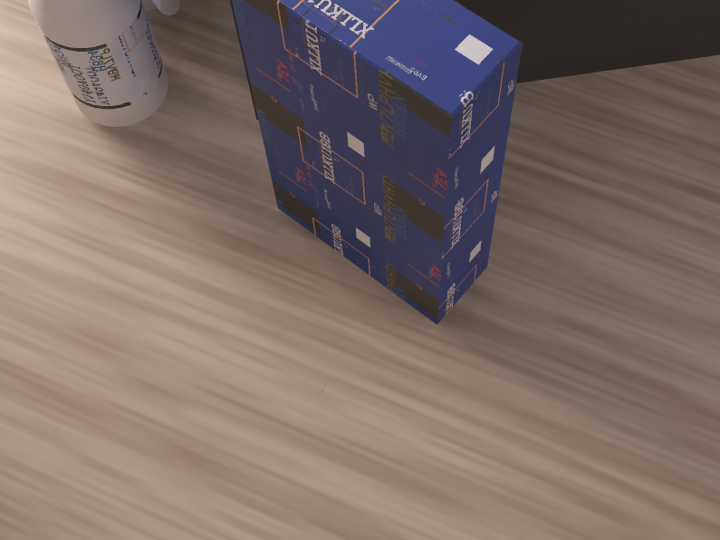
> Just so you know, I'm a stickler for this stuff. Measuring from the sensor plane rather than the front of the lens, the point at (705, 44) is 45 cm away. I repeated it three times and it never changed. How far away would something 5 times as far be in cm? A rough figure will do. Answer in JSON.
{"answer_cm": 225}
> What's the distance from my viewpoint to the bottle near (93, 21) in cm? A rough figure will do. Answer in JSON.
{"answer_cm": 40}
